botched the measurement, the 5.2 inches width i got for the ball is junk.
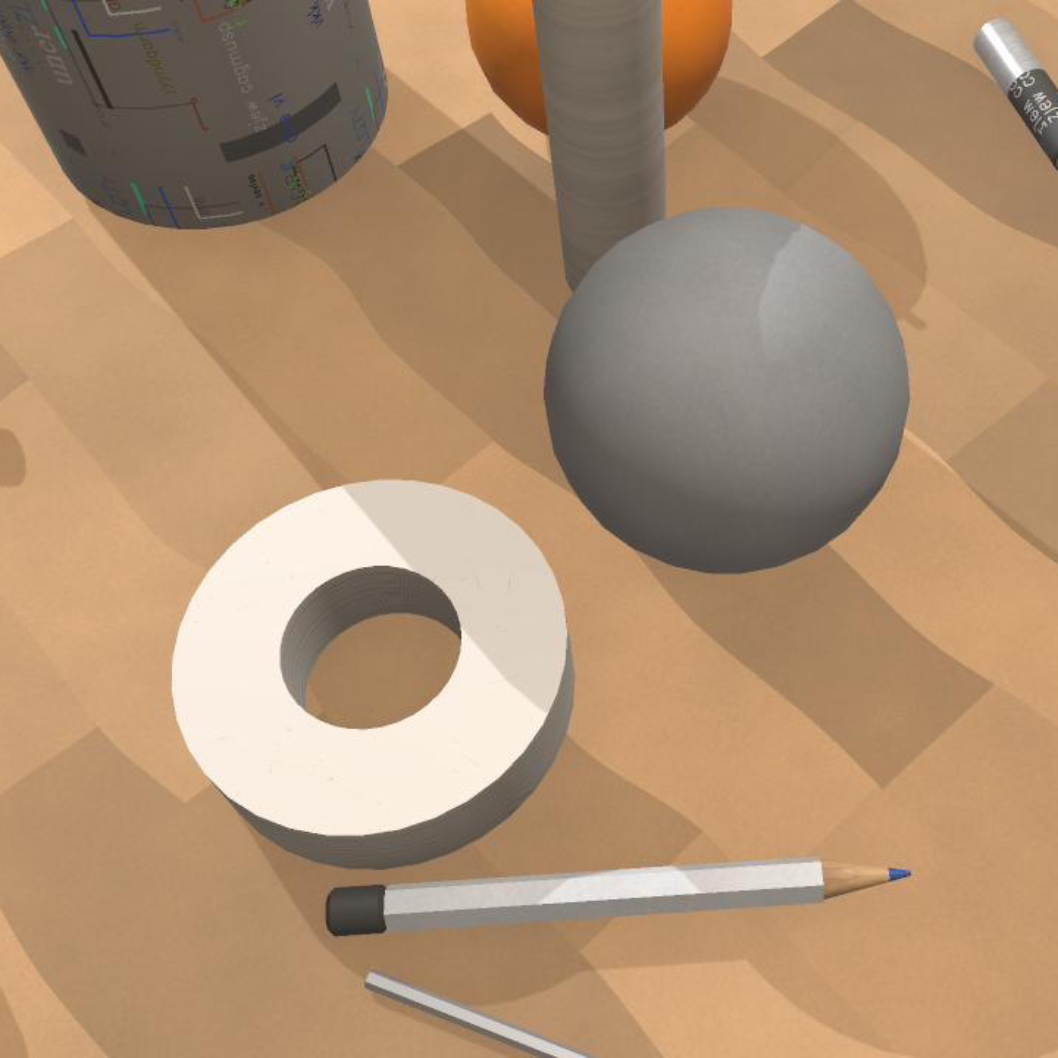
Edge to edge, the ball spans 2.5 inches.
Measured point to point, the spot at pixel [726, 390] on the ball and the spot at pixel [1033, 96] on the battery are 6 inches apart.
